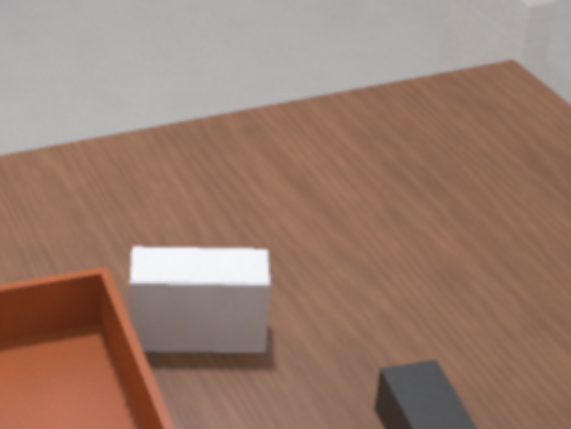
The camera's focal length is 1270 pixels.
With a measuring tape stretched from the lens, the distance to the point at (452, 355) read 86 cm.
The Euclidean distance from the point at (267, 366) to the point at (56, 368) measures 13.9 cm.
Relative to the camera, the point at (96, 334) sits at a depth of 84.8 cm.
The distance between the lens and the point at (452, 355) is 86 cm.
